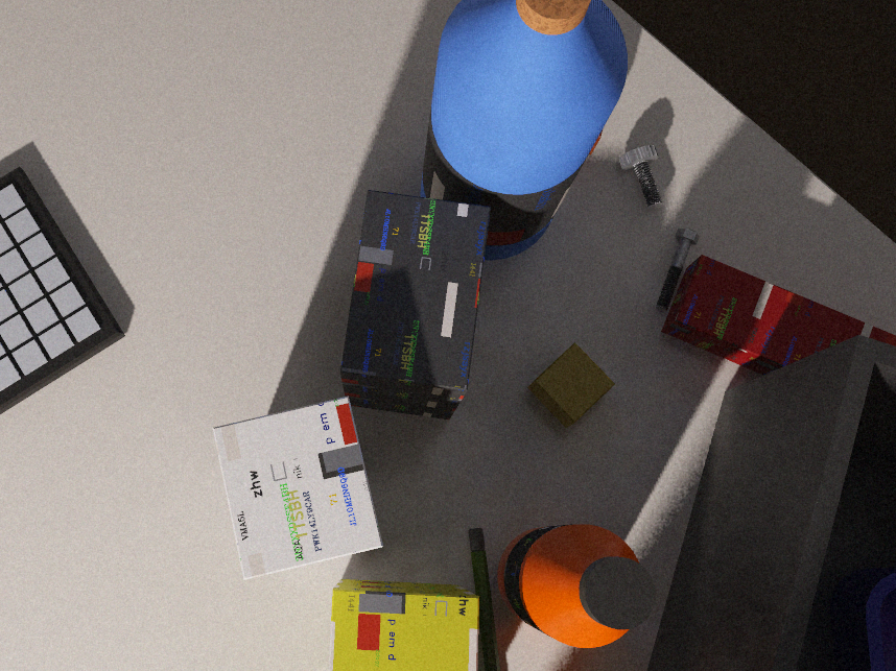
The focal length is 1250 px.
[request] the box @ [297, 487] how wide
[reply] 2.6 inches
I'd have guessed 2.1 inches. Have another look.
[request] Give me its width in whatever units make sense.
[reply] 2.6 inches
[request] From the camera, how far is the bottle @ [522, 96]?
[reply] 21.5 inches
